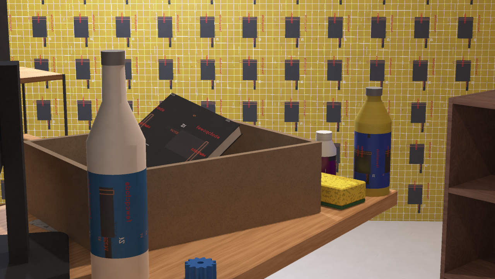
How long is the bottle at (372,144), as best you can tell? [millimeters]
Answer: around 197 mm
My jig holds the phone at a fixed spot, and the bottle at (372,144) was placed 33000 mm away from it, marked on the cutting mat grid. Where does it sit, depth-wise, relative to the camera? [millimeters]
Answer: About 1476 mm, going by the photo. Is 33000 mm a typo?
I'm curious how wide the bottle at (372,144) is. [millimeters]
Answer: around 65 mm
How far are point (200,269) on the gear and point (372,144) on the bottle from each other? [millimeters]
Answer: around 512 mm
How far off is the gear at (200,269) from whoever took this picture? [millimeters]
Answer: around 1080 mm
